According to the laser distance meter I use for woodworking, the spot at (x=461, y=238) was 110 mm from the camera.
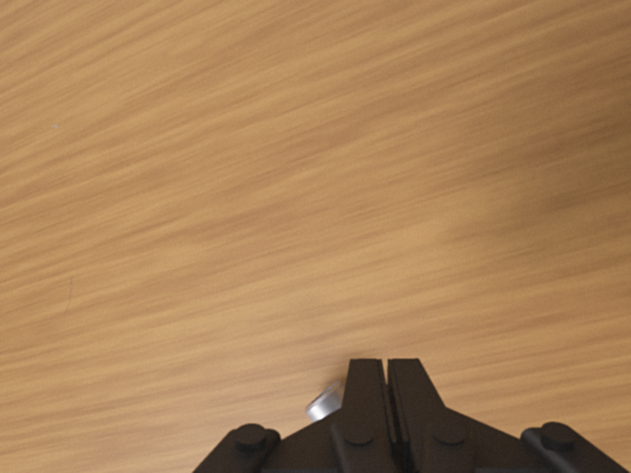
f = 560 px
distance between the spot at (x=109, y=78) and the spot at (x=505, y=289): 101 mm
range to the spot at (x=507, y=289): 108 mm
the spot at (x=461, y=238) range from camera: 110 mm
